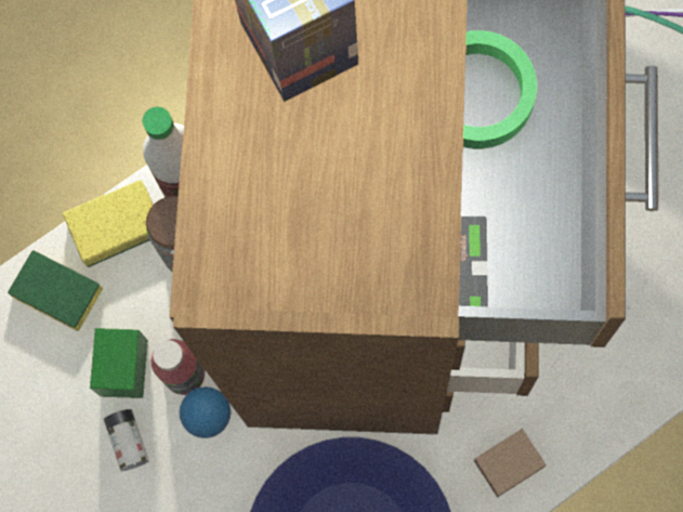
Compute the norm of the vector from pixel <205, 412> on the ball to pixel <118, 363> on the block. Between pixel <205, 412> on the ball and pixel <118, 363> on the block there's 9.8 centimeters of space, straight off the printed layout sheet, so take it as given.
9.8 centimeters

